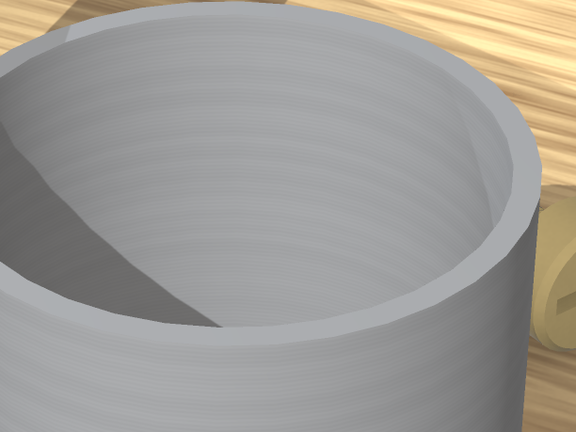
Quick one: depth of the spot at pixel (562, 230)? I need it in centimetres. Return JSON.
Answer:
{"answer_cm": 44.2}
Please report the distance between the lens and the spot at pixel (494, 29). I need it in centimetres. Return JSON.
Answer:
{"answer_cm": 53.3}
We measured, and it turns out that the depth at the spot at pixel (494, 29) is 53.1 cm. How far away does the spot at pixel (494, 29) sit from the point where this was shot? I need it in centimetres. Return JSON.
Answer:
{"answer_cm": 53.1}
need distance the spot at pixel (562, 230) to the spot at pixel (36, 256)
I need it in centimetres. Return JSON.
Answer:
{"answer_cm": 12.3}
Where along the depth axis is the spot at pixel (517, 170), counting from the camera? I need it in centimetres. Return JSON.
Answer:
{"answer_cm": 30.7}
